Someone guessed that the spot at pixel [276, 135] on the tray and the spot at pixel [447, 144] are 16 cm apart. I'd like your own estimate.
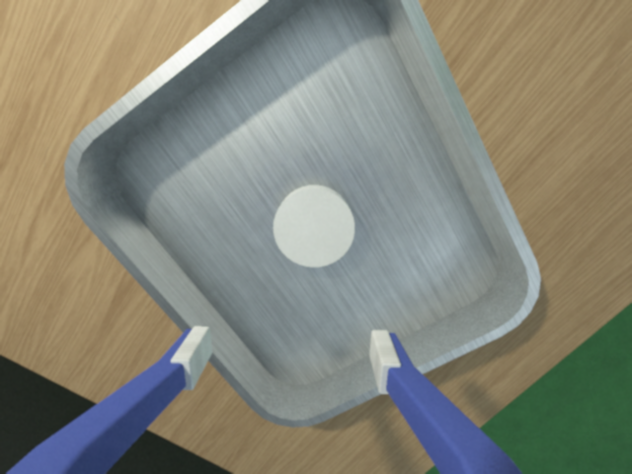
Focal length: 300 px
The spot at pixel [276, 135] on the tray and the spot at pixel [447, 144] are 11.9 cm apart.
